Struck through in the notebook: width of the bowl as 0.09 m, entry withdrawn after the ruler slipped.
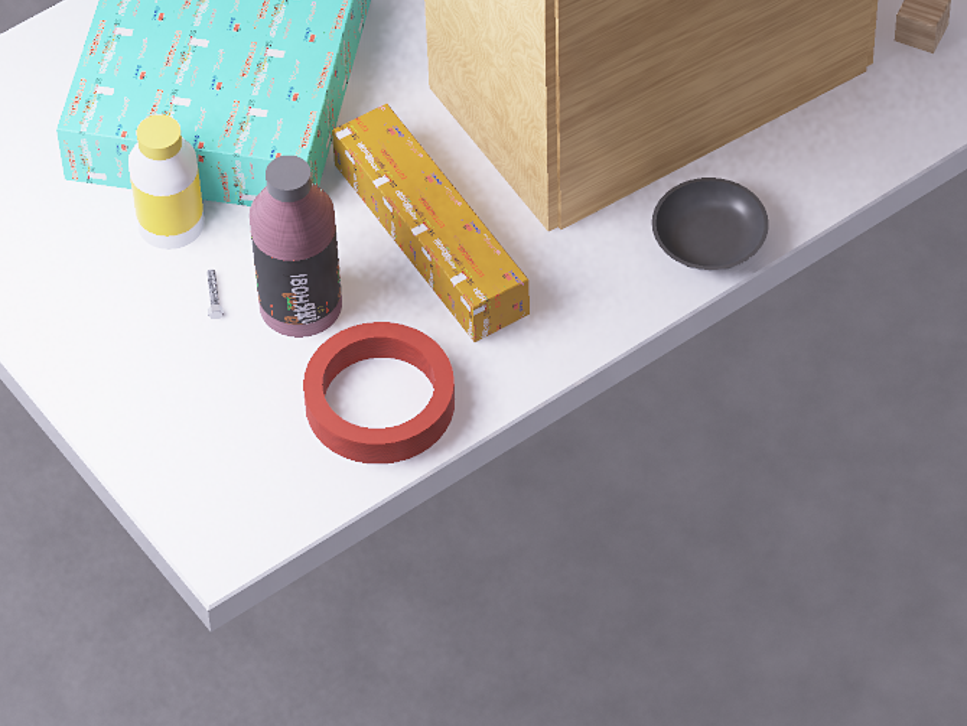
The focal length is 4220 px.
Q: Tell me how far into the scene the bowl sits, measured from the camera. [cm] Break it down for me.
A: Real size: about 8.1 cm
Endpoints: (653, 224), (768, 224)
Apparent size = 768 - 653 = 115 px
Distance from the camera = focal length * real size / apparent size = 4220 * 8.1 / 115 = 297.2 cm
